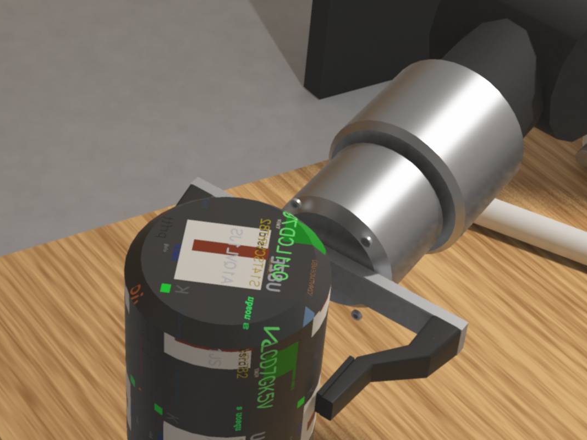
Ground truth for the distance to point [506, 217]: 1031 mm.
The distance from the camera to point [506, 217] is 1031 mm.
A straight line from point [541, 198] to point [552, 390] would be 194 mm long.
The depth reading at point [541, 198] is 1082 mm.
